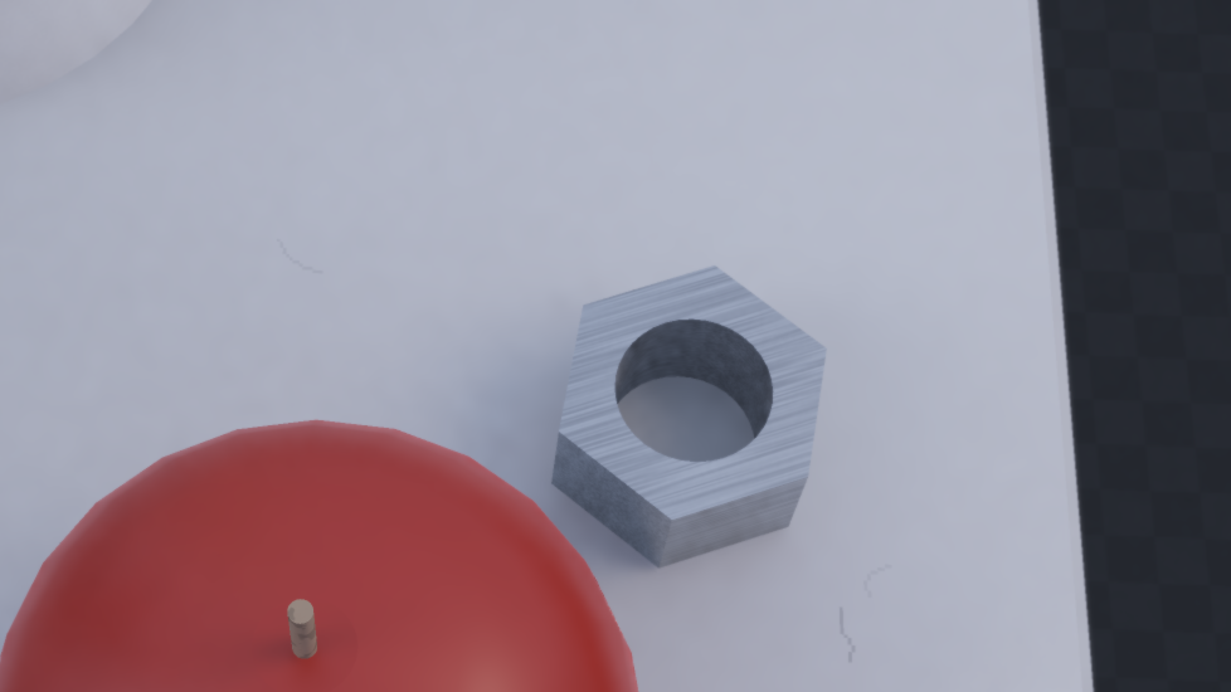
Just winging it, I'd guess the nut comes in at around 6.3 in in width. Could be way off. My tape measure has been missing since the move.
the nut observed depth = 12.3 in
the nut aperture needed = 1.3 in
